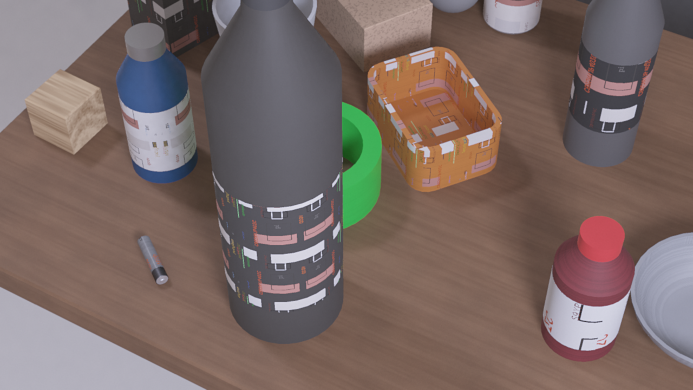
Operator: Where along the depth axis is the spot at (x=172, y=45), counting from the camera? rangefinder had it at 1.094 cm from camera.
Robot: It looks closer to 1.094 m, so I'd double-check that 1.094 cm.
